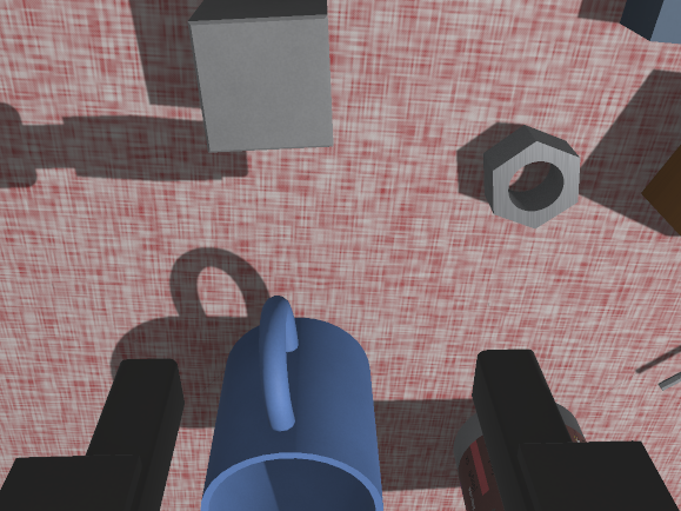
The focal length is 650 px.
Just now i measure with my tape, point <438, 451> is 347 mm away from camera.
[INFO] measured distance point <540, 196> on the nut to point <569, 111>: 34 mm
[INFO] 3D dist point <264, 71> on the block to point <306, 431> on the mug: 128 mm
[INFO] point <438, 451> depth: 347 mm
